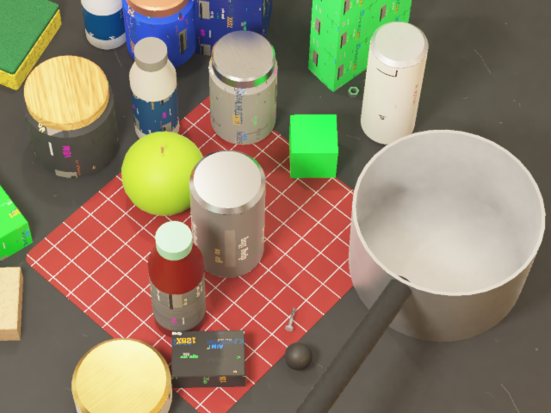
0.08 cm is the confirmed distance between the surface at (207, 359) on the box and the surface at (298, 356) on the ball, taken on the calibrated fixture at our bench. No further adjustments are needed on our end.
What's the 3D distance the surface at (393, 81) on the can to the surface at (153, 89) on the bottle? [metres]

~0.22 metres

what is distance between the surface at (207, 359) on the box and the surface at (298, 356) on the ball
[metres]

Roughly 0.08 metres. The 0.08 cm figure must have the wrong number or unit.

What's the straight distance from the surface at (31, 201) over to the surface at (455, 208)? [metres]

~0.4 metres

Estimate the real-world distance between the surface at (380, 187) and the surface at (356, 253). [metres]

~0.09 metres

